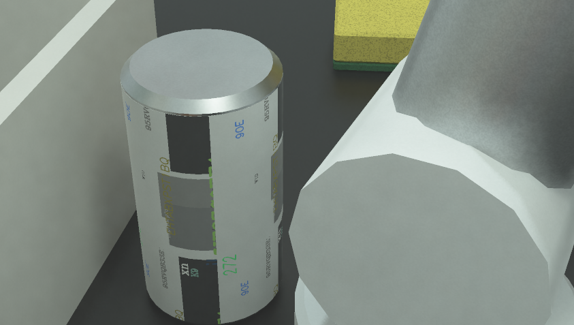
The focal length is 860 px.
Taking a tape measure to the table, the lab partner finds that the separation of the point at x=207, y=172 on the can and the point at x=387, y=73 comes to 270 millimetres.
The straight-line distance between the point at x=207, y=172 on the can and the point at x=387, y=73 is 270 millimetres.
